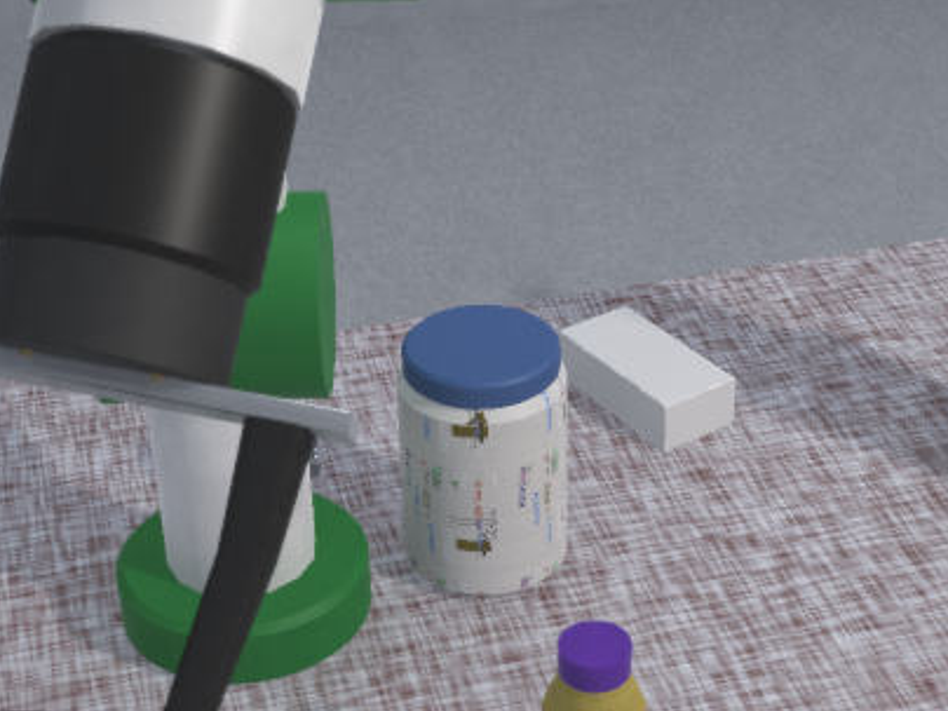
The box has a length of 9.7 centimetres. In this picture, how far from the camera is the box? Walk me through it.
Physical size = 9.7 cm (as stated)
Edges: (568, 327), (718, 427)
Size in the image = √((718 − 568)² + (427 − 327)²) = 180 px
Focal length ≈ 2020 px
Depth = focal length × physical size / size in the image = 2020 × 9.7 / 180 = 108.9 cm
